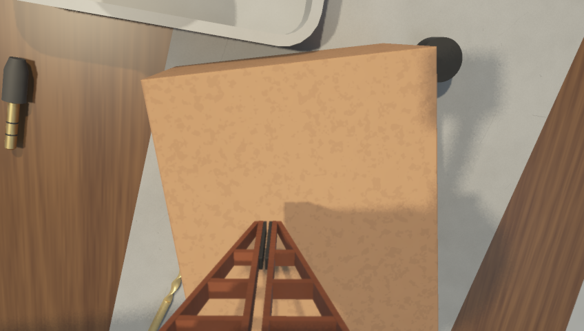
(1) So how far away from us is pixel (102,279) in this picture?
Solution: 30.1 cm
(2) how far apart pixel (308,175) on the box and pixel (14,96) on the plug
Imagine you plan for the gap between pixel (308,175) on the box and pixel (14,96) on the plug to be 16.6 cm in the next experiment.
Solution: 18.1 cm
